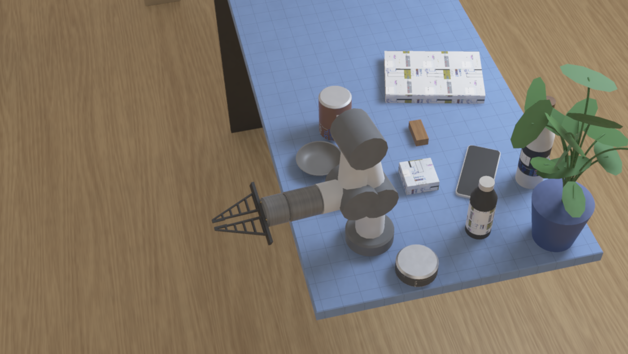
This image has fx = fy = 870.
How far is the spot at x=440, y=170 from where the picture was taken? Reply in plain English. Estimated at 192cm.
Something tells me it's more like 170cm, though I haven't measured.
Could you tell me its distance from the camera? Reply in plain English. Roughly 192cm from the viewpoint.
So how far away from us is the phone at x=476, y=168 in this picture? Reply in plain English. It's 191cm away.
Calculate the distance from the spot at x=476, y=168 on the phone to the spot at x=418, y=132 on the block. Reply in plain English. ~16cm
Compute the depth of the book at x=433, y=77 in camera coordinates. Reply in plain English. I'd estimate 208cm.
